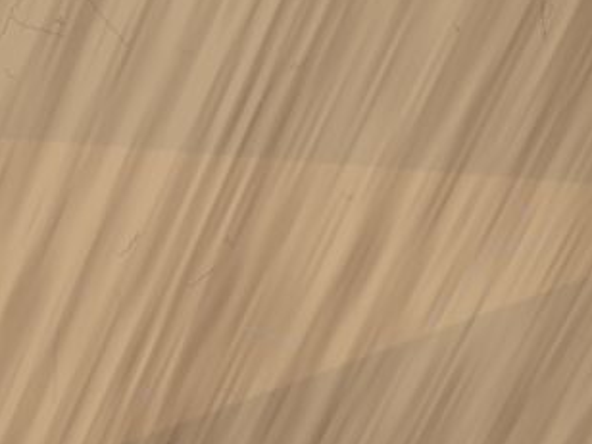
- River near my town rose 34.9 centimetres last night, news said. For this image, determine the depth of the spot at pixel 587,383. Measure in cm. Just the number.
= 11.9
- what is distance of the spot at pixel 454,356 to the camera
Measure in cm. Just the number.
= 11.6
